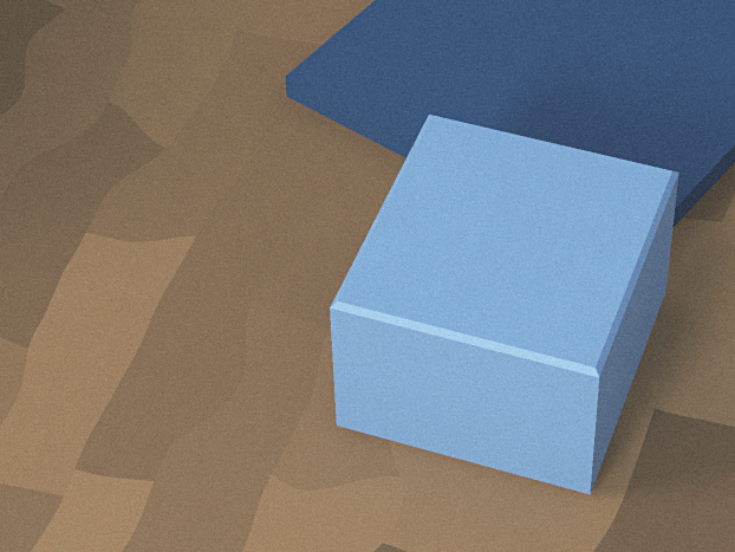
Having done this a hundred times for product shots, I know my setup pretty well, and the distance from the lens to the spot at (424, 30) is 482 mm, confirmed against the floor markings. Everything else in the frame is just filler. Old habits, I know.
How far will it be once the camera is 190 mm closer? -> 292 mm
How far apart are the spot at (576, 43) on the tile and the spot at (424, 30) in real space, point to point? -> 34 mm
